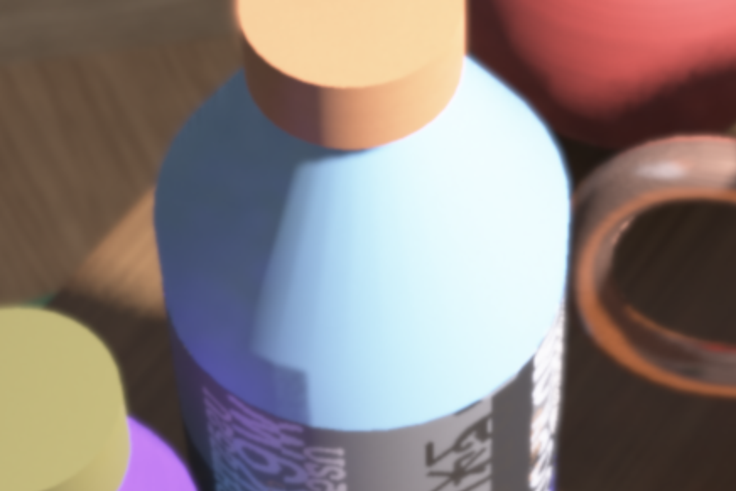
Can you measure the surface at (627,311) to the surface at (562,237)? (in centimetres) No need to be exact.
roughly 7 centimeters

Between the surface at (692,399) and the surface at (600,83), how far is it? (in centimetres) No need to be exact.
Just about 6 centimeters.

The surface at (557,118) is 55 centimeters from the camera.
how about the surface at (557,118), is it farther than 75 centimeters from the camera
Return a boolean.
false

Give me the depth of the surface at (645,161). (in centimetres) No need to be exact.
47 centimeters from the camera.

